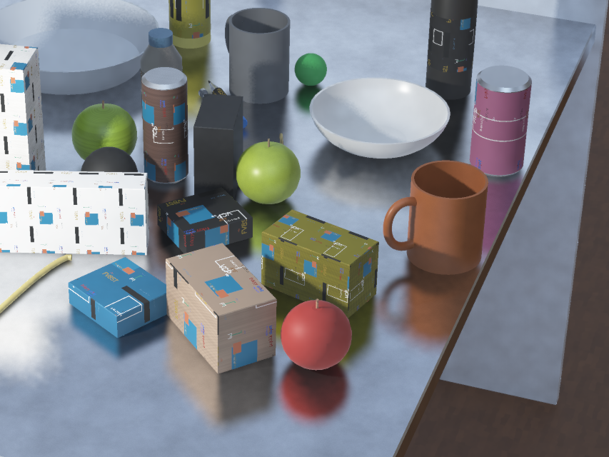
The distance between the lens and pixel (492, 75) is 2.09 m.
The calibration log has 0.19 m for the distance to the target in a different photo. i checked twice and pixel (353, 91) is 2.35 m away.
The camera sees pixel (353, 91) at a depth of 2.35 m.
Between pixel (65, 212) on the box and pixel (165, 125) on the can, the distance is 0.19 m.
